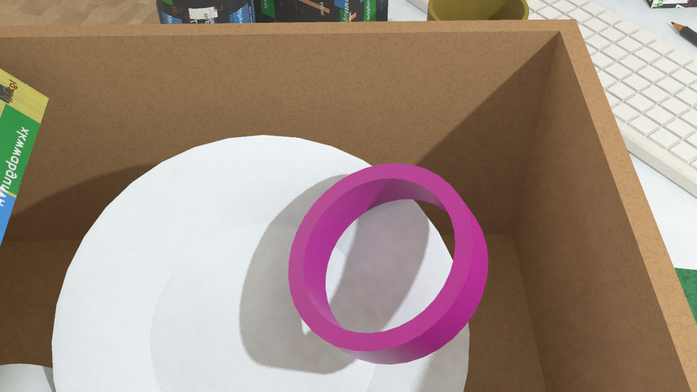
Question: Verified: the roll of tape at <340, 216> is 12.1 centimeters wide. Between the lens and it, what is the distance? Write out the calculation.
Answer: True span = 12.1 cm (from the question)
Edge pixels: (310, 328), (465, 204)
Span in pixels = √((465 - 310)² + (328 - 204)²) = 198 px
Focal length ≈ 750 px
Distance = focal length · true span / span in pixels = 750 · 12.1 / 198 = 45.8 cm
